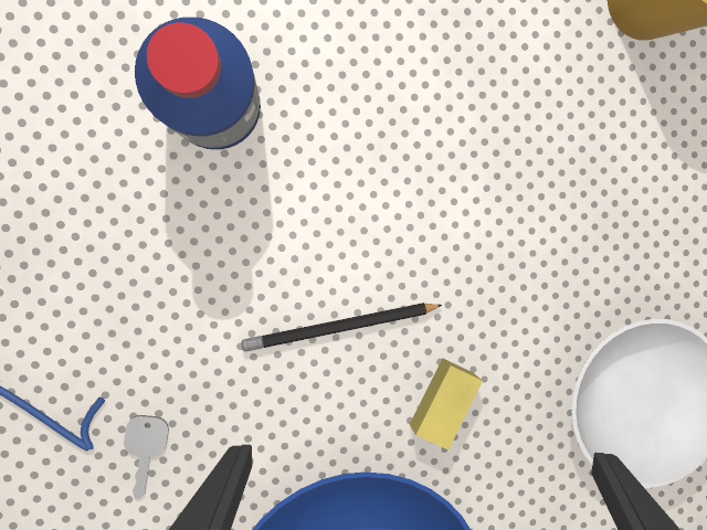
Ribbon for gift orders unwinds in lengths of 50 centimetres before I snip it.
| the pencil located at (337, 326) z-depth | 41.5 centimetres. |
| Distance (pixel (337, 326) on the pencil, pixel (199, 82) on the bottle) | 18.6 centimetres. |
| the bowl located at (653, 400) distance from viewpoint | 44.6 centimetres. |
